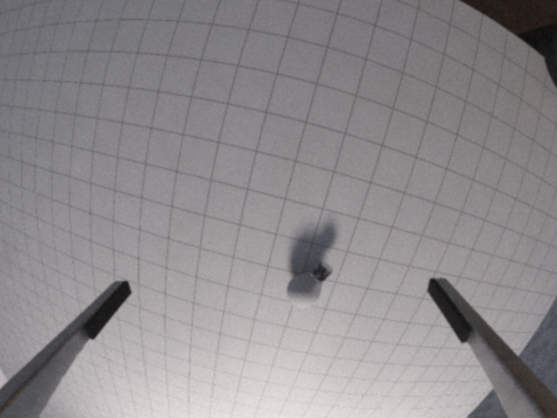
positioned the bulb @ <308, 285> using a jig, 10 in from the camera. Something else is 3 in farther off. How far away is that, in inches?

13 in

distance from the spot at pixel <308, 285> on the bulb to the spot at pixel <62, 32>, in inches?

approx. 15.8 in

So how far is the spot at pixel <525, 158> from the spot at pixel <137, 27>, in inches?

approx. 17.2 in

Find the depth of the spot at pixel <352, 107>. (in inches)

approx. 9.2 in

